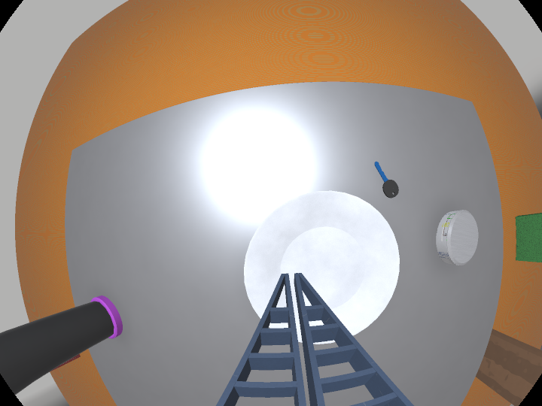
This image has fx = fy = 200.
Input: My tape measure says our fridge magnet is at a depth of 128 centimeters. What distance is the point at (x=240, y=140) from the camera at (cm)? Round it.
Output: 28
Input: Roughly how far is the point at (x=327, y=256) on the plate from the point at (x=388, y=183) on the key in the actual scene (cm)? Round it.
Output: 13
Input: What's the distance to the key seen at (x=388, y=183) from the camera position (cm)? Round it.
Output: 25
